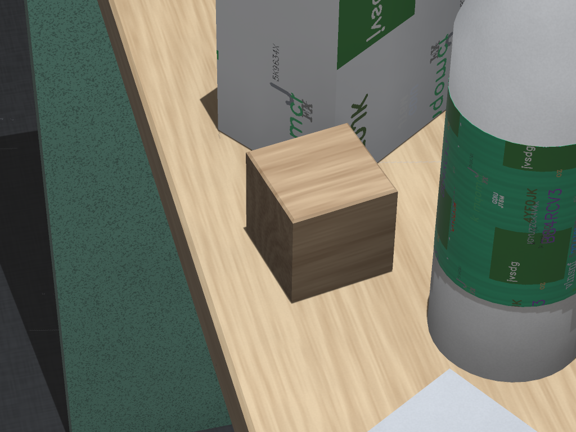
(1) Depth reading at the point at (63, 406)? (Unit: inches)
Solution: That's 60.4 inches.
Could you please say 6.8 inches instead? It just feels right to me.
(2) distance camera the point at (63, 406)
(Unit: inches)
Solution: Its depth is about 60.4 inches.
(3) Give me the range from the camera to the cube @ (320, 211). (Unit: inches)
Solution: Looks like 27.2 inches.
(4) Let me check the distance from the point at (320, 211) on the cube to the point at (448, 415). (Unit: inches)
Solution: About 4.2 inches, straight-line.
